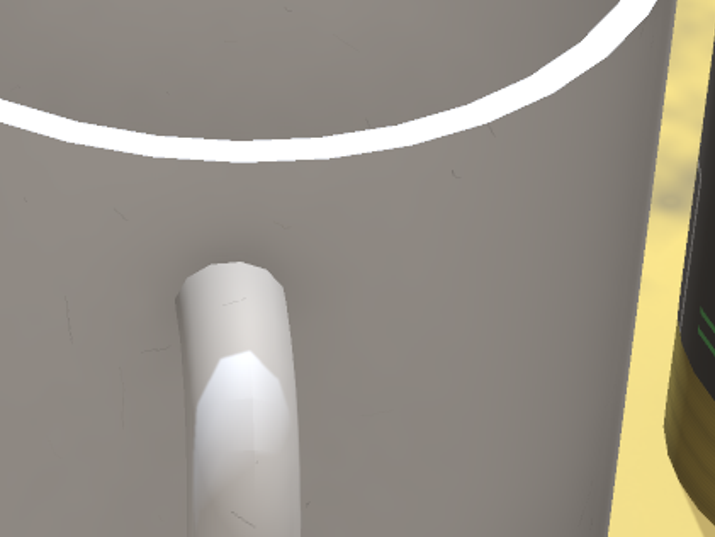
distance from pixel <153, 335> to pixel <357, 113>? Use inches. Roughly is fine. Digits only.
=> 4
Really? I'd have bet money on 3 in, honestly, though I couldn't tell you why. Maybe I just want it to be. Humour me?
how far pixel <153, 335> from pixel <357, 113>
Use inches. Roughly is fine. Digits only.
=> 4
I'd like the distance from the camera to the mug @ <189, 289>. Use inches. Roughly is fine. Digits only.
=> 22
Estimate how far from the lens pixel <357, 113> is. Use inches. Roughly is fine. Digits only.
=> 25
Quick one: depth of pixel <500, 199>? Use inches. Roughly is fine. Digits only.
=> 22
